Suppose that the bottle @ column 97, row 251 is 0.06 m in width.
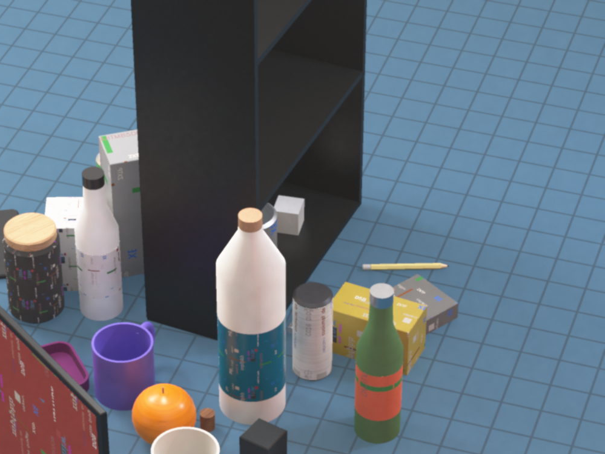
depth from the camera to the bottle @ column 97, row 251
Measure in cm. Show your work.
Real span: about 6.0 cm (given)
Opposite edges: (76, 245), (119, 242)
Span in the image = sqrt((119 - 76)^2 + (245 - 242)^2) = 43 px
Focal length: about 2250 px
Distance = focal length * real span / span in the image = 2250 * 6.0 / 43 = 314.0 cm
